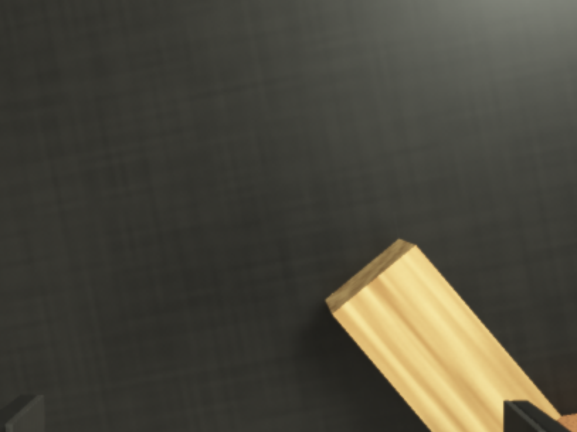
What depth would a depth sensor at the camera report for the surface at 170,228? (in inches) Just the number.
6.2

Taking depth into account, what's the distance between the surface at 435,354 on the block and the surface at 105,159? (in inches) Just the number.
4

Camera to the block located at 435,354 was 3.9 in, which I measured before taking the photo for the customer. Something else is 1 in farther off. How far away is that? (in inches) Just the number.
4.9

